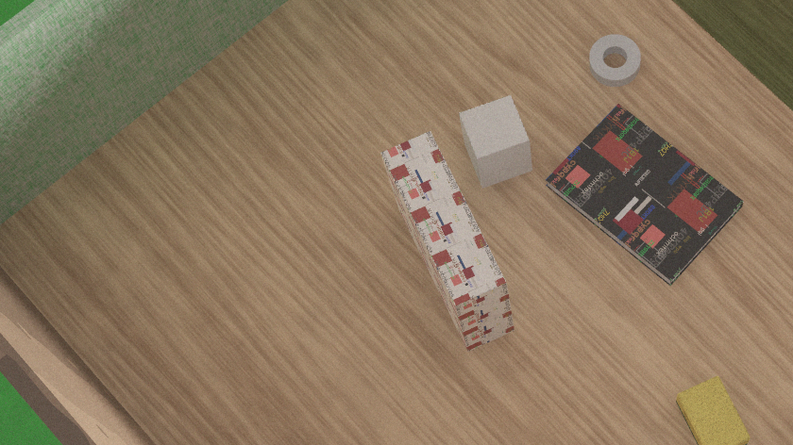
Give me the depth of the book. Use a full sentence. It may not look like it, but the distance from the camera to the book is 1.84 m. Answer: The book is at a depth of 1.84 m.
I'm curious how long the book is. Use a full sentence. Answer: The true length of the book, not its pixel size, is 0.21 m.
